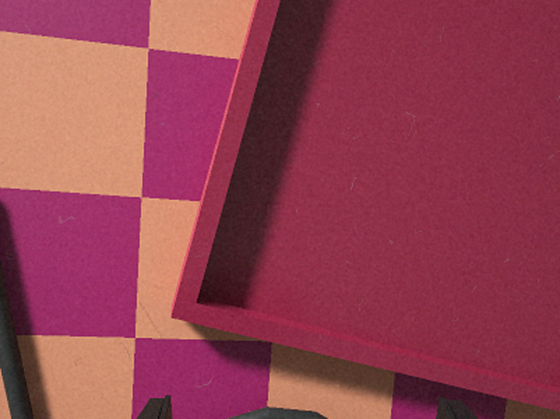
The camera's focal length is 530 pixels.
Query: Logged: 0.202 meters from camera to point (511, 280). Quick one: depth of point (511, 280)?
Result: 0.202 meters
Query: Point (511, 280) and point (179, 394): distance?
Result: 0.132 meters
